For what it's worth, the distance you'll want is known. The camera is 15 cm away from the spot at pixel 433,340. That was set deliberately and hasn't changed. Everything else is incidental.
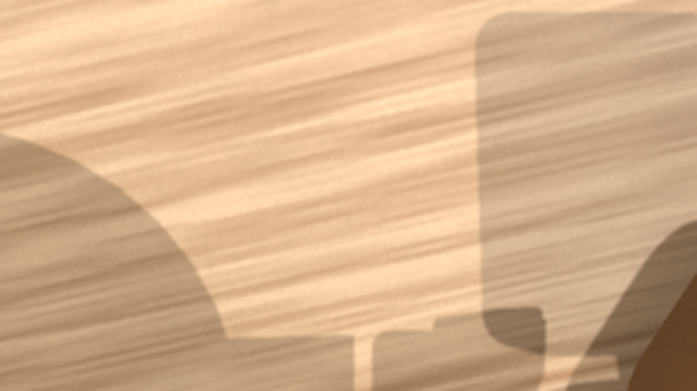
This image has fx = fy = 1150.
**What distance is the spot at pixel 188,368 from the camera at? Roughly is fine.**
15 cm

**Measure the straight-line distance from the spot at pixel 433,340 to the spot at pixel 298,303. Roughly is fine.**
2 cm

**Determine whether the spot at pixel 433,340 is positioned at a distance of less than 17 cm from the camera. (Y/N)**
Y

